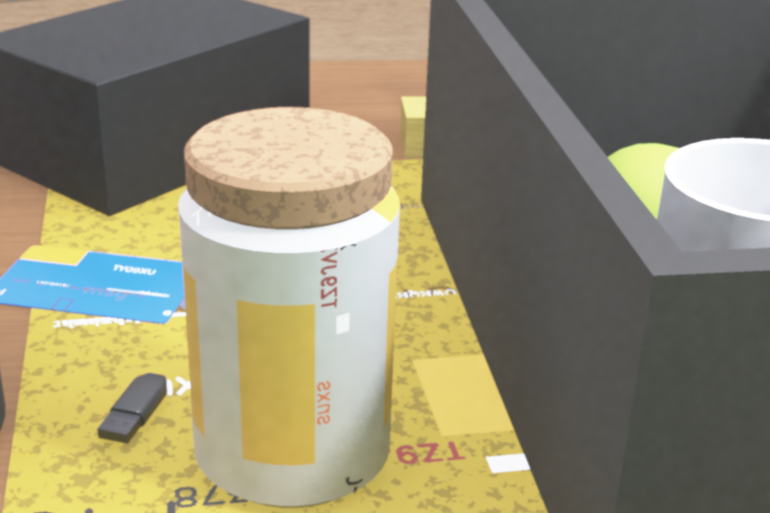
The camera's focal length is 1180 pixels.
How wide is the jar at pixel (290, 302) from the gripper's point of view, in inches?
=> 2.6
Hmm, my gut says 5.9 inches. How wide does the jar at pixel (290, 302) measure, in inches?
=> 2.6
